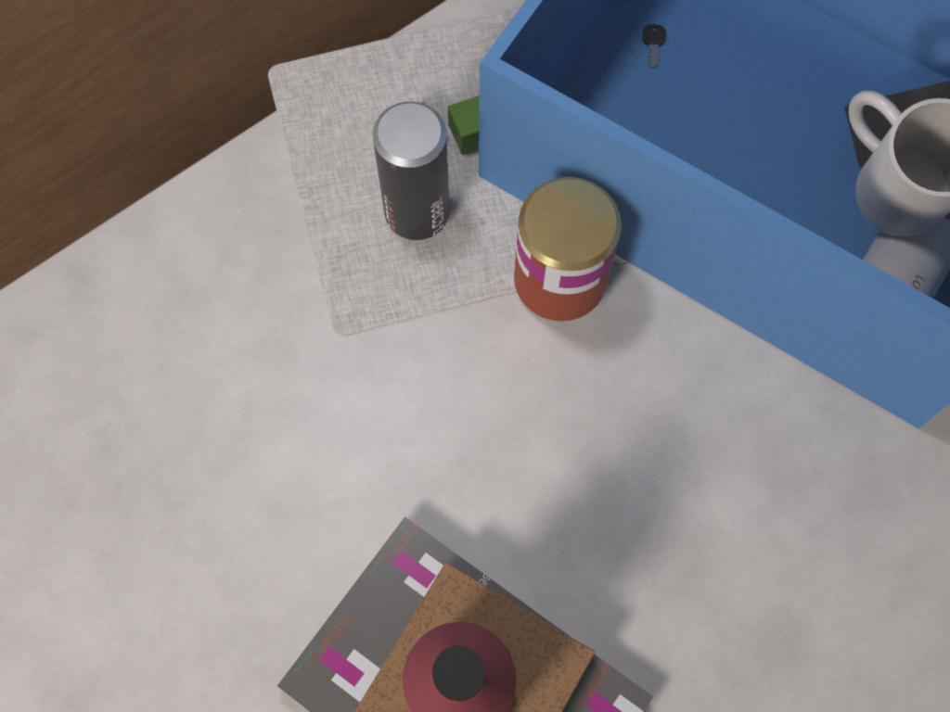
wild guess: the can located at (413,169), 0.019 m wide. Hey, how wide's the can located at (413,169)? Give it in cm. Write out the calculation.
Depth ≈ 91.6 cm
Opposite edges: (378, 172), (447, 169)
Apparent size = √((447 − 378)² + (172 − 169)²) = 69 px
Focal length ≈ 1250 px
Real size = depth × apparent size ÷ focal length = 91.6 × 69 ÷ 1250 = 5.1 cm
